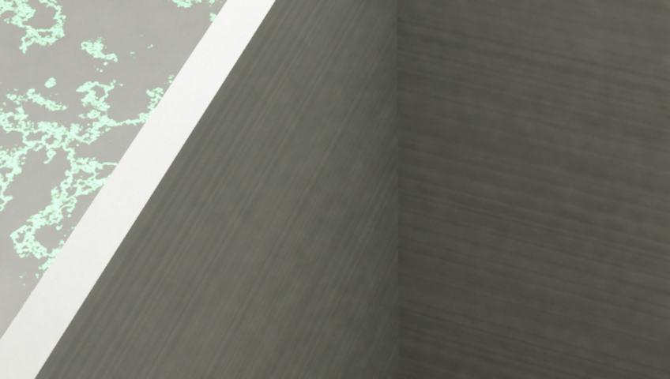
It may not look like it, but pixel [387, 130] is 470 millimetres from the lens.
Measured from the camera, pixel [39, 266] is 1848 millimetres away.
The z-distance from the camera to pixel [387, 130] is 470 millimetres.
